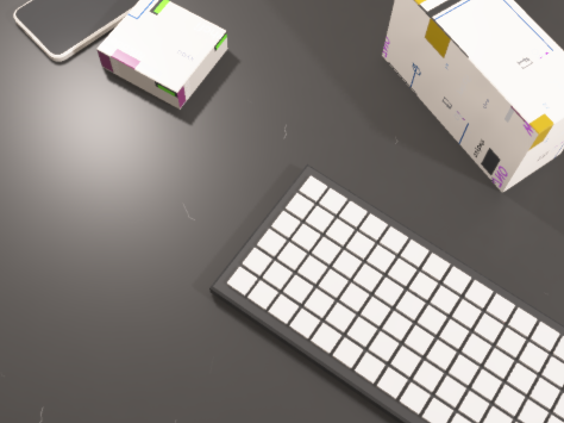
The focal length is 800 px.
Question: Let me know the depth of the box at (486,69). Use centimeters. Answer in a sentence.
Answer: It's 59.1 centimeters away.

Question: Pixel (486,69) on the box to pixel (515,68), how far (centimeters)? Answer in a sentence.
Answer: It comes to 2.3 centimeters.

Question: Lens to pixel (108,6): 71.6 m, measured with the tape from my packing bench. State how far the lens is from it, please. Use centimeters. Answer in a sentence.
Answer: About 71.6 centimeters, going by the photo. Is 71.6 m a typo?

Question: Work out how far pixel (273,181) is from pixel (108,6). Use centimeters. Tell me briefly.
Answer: About 22.4 centimeters.

